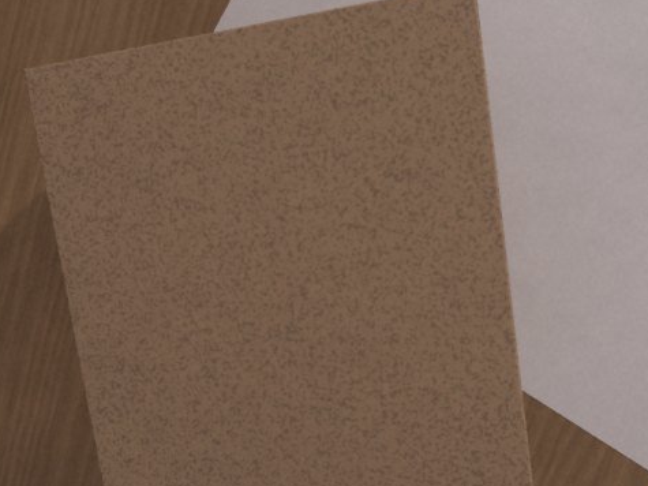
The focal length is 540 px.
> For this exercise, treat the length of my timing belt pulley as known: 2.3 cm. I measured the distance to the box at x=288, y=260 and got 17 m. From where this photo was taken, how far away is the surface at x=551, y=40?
21.9 cm
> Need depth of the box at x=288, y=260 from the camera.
That 17 m doesn't fit this picture. I'd estimate 16.7 cm.
